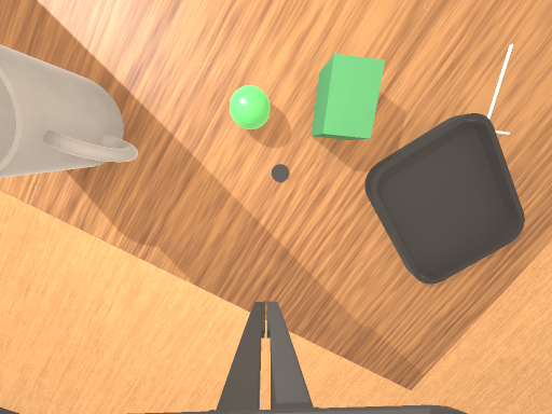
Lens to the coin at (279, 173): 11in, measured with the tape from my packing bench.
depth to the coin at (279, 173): 11in.
